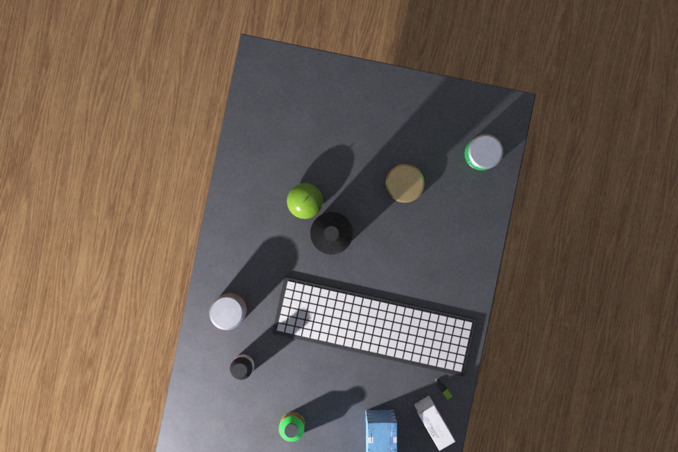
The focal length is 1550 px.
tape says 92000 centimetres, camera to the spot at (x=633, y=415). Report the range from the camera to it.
About 426 centimetres, going by the photo. Is 92000 centimetres a typo?
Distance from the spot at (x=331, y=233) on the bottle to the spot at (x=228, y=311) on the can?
34 centimetres
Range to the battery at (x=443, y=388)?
340 centimetres
